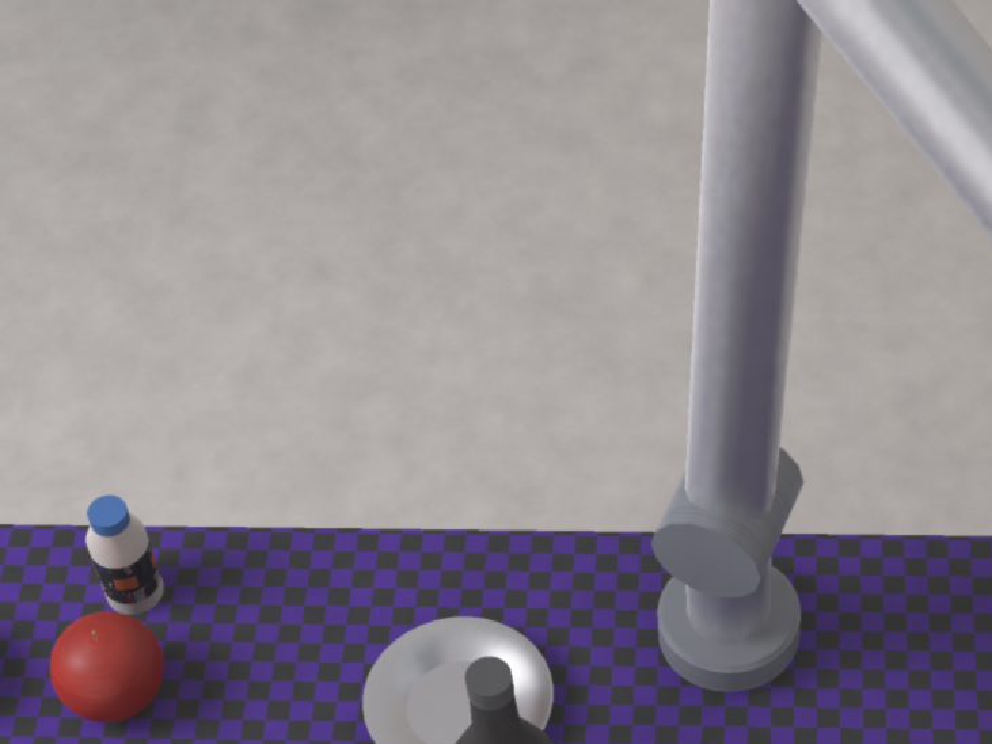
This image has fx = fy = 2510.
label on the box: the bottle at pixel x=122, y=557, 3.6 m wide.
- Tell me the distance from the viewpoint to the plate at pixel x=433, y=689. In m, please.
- That's 1.92 m.
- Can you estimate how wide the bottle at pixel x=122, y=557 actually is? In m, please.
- Roughly 0.04 m. The 3.6 m figure must have the wrong number or unit.
